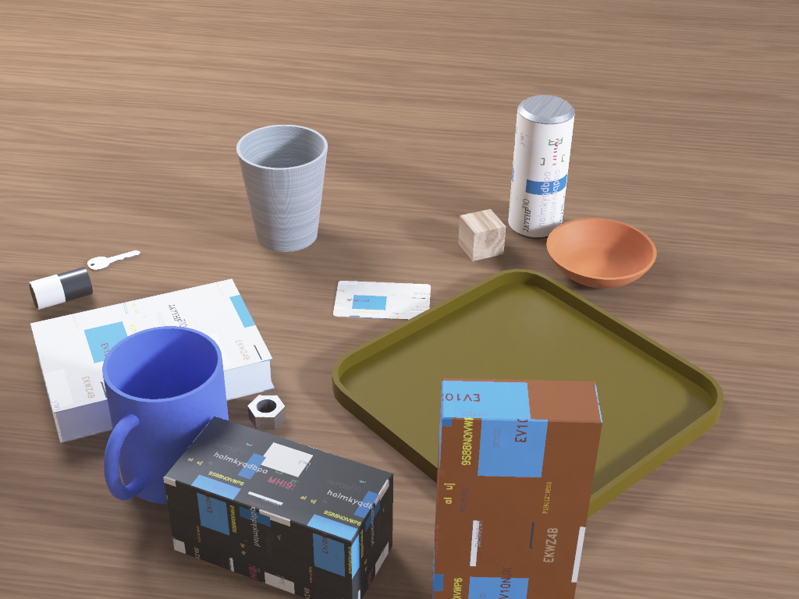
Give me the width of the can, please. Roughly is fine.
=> 0.05 m
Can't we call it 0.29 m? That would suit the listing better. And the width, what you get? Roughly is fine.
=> 0.05 m
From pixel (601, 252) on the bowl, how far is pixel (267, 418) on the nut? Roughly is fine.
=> 0.39 m
